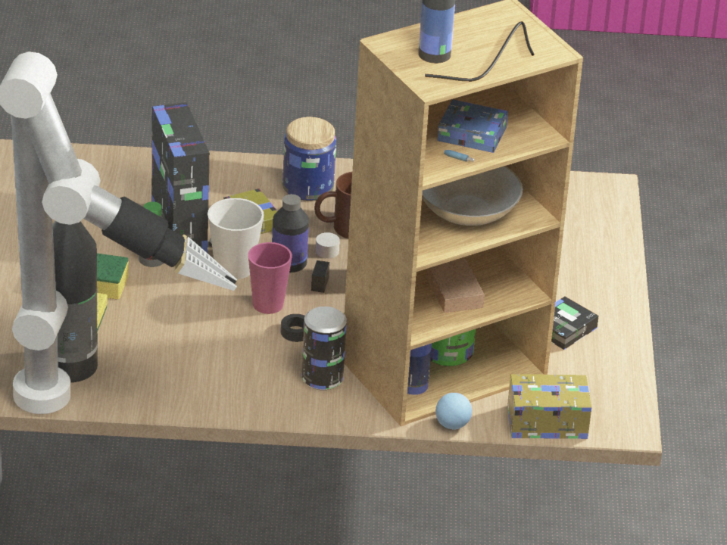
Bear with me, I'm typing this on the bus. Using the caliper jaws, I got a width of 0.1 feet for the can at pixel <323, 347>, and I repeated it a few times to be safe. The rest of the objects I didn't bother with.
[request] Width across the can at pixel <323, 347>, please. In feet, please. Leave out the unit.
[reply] 0.1
